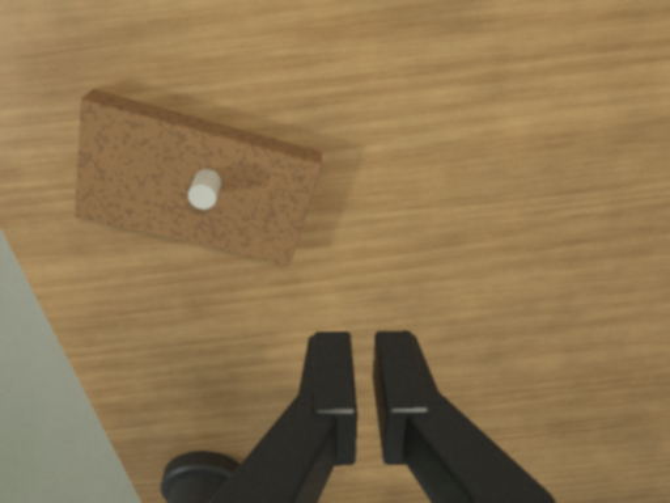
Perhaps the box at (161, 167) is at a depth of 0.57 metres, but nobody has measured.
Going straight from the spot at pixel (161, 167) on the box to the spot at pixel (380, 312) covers 0.223 metres.
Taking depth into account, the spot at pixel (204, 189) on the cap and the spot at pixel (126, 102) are 0.079 metres apart.
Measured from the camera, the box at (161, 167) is 0.354 metres away.
